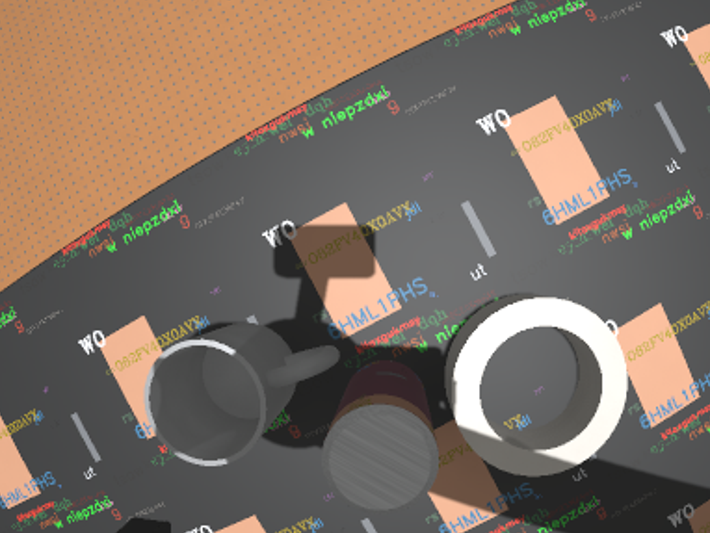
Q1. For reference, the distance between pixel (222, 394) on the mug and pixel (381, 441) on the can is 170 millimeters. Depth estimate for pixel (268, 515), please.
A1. The camera is 386 millimeters from pixel (268, 515).

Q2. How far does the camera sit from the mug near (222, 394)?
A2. The camera is 384 millimeters from the mug near (222, 394).

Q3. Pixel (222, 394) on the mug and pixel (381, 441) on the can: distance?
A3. It comes to 170 millimeters.

